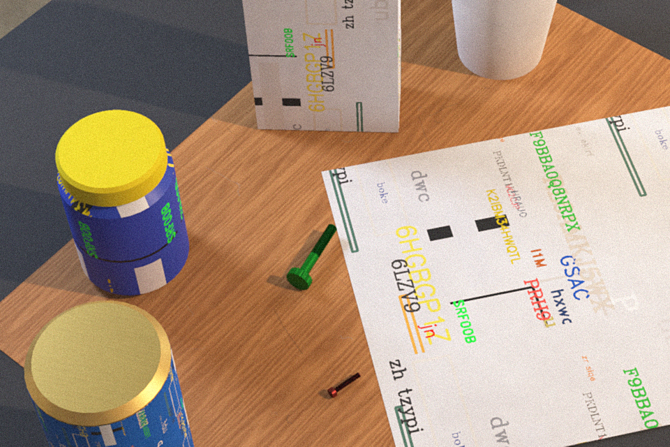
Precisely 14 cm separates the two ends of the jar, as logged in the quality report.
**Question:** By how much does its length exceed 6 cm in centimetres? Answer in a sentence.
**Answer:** It works out to 8 cm.

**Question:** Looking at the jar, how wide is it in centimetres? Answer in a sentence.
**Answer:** Edge to edge, the jar spans 7.9 cm.

